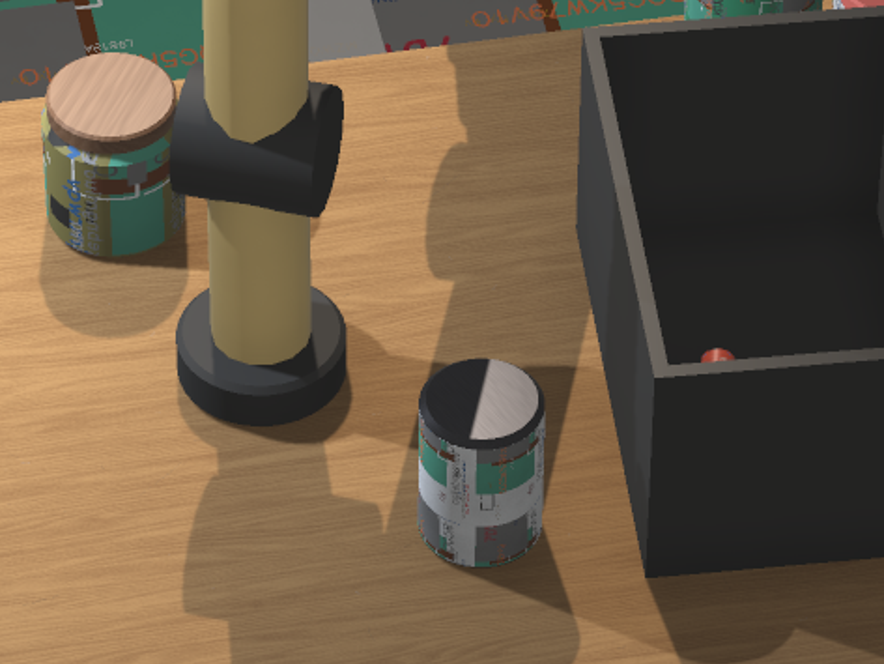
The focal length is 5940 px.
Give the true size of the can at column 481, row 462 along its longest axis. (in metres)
0.13
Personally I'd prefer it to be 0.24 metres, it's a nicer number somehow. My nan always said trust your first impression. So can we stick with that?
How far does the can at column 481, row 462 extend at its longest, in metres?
0.13
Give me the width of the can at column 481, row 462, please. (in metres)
0.07
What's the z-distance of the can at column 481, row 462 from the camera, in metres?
3.46
